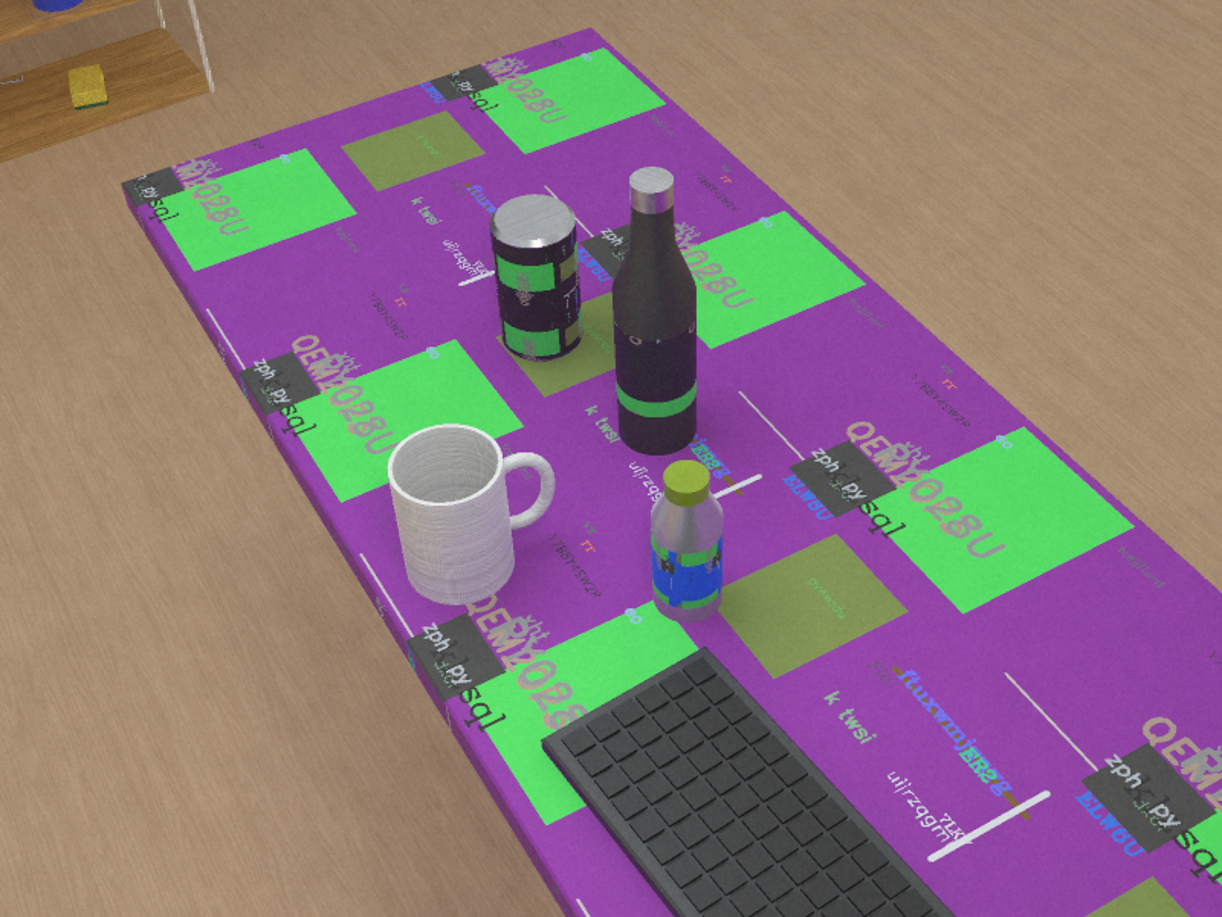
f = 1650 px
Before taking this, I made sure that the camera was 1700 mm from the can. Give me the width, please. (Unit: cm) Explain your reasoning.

Distance = 170.0 cm, as given
Opposite edges: (496, 282), (577, 273)
Size in the image = sqrt((577 - 496)**2 + (282 - 273)**2) = 81 px
True size = distance * size in the image / focal length = 170.0 * 81 / 1650 = 8.3 cm
